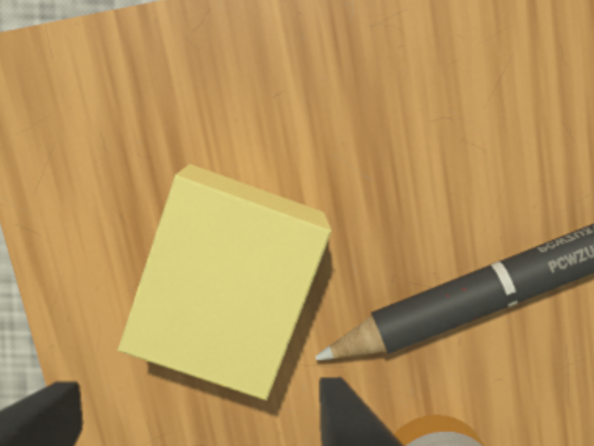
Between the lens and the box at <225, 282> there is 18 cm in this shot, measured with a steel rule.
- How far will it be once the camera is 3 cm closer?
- 15 cm
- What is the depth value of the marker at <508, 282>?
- ~20.2 cm
